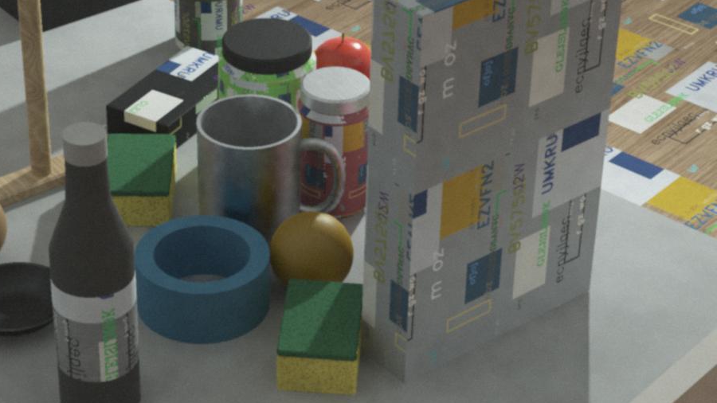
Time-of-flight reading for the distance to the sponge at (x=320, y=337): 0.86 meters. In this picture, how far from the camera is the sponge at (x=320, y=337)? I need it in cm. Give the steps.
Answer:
Depth ≈ 86.0 cm (given)
So the depth is 86.0 cm.
